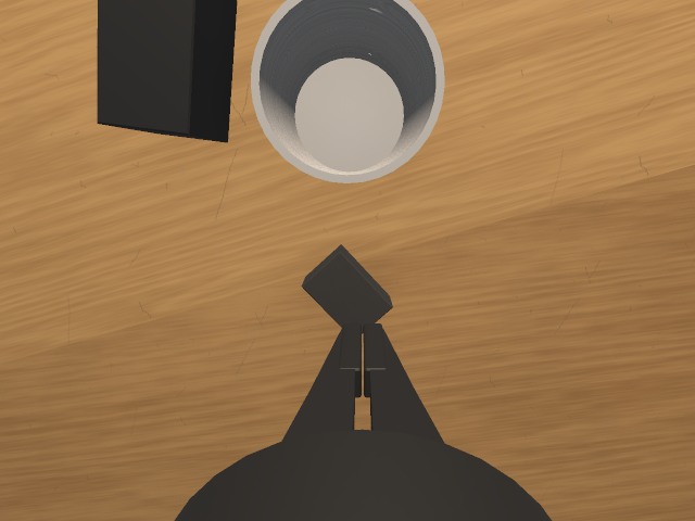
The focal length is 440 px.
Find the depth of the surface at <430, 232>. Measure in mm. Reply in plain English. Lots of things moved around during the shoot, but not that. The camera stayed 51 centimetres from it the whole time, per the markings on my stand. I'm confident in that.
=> That's 510 mm.
